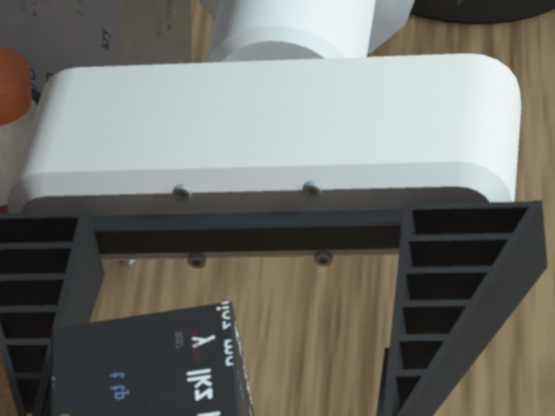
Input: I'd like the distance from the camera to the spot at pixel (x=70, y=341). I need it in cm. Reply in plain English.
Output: The range from the camera to the spot at pixel (x=70, y=341) is 52.4 cm.
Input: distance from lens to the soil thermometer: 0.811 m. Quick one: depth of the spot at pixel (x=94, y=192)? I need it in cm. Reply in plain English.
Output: The depth of the spot at pixel (x=94, y=192) is 57.5 cm.
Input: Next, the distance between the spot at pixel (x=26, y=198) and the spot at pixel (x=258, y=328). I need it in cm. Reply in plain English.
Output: The straight-line distance between the spot at pixel (x=26, y=198) and the spot at pixel (x=258, y=328) is 22.9 cm.
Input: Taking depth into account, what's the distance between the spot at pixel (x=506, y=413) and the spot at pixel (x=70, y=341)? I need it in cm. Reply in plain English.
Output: The spot at pixel (x=506, y=413) and the spot at pixel (x=70, y=341) are 27.5 cm apart.
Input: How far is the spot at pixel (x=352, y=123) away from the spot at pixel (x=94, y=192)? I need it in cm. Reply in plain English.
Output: A straight line from the spot at pixel (x=352, y=123) to the spot at pixel (x=94, y=192) would be 6.9 cm long.
